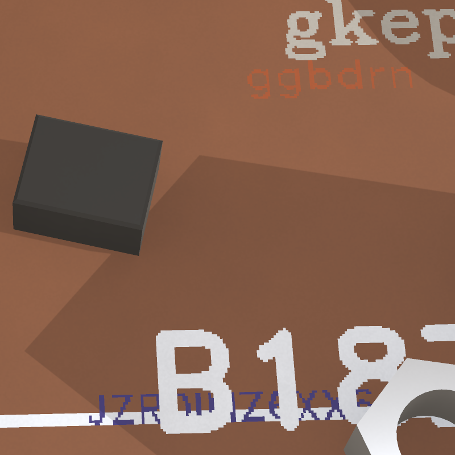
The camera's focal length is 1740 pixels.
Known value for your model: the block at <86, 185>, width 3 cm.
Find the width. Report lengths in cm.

3 cm

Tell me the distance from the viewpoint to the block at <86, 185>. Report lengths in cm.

39 cm

